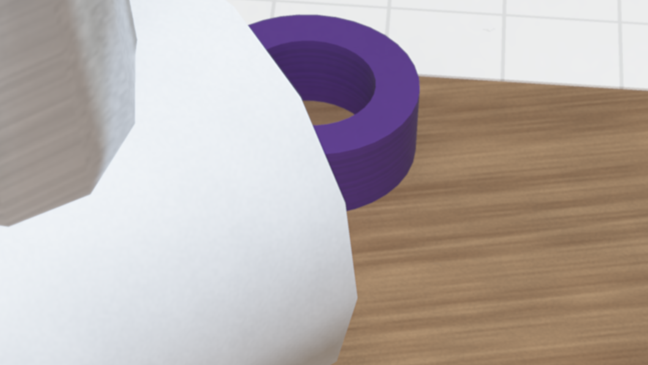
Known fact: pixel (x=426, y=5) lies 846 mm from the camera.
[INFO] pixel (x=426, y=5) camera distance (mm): 846
